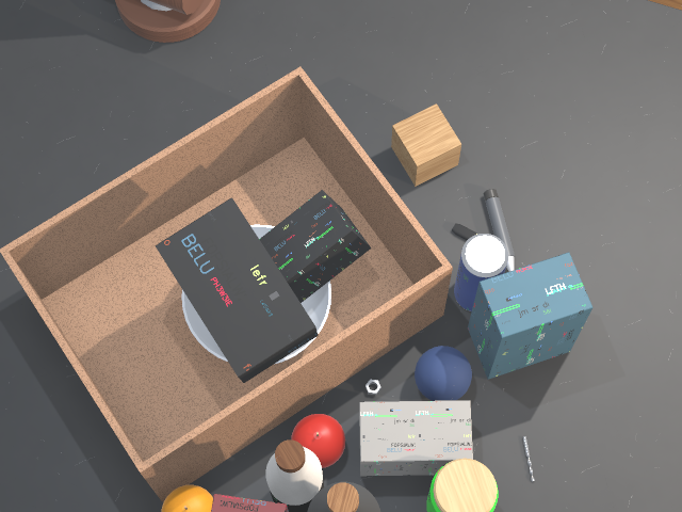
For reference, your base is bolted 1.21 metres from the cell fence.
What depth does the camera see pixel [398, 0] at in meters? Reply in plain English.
In camera coordinates, pixel [398, 0] has a depth of 1.79 metres.
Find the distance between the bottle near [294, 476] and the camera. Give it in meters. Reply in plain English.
The range from the camera to the bottle near [294, 476] is 1.37 metres.
